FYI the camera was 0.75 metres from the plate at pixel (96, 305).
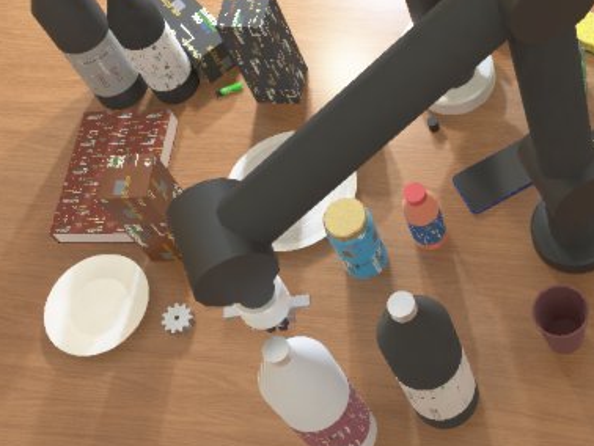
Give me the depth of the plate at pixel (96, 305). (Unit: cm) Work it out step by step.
Depth = 75.0 cm, as given
There's nothing to calculate: the depth is 75.0 cm.
